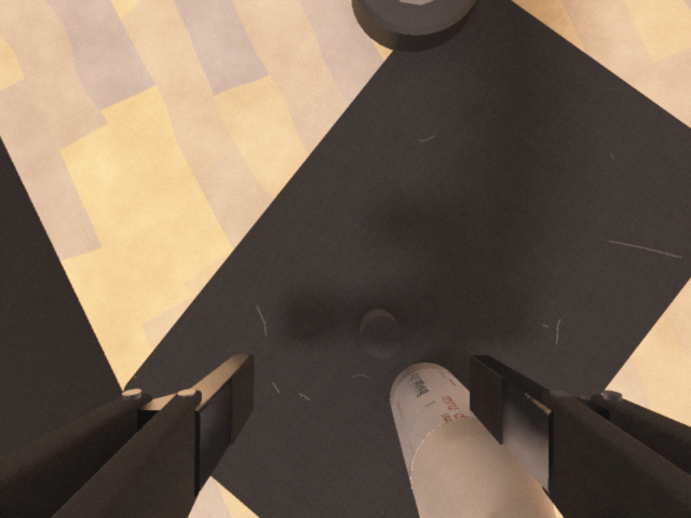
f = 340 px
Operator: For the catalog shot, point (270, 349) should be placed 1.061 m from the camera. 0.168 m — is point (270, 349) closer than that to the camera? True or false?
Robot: false
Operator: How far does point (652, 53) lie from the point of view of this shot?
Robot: It's about 0.238 m away.
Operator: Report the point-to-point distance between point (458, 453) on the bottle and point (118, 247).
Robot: About 0.252 m apart.
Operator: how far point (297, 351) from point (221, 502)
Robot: My estimate is 0.116 m.
